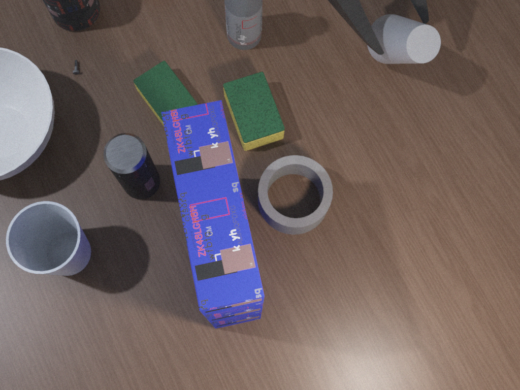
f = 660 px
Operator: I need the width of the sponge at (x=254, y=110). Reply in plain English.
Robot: The span of the sponge at (x=254, y=110) from edge to edge is 6.3 cm.
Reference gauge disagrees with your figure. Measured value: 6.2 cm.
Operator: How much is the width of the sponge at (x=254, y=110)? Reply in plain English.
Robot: For the sponge at (x=254, y=110), the width is 6.2 cm.
